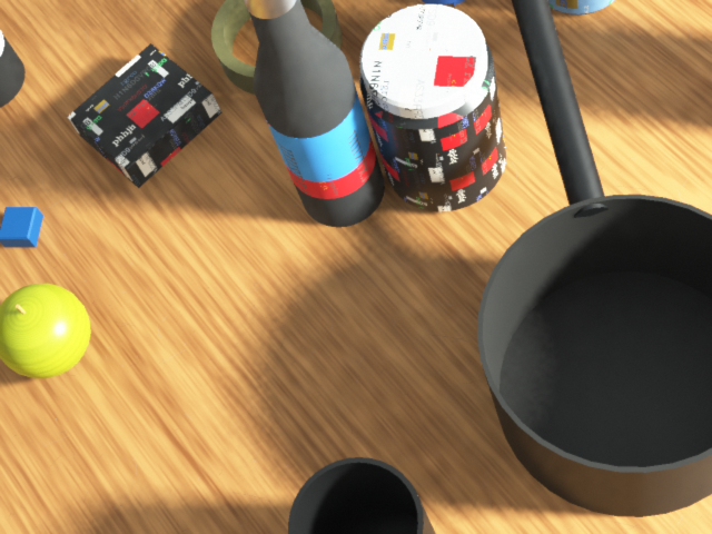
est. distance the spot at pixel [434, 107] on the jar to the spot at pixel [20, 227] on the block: 13.1 inches
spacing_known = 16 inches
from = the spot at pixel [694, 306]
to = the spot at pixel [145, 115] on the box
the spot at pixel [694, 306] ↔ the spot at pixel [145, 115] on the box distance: 16 inches
